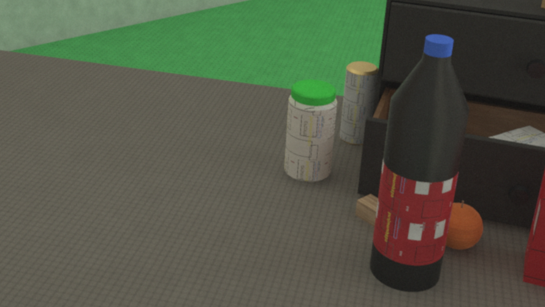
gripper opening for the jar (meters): 0.07
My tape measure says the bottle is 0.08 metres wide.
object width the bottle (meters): 0.08
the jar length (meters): 0.14
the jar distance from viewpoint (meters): 1
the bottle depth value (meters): 0.77
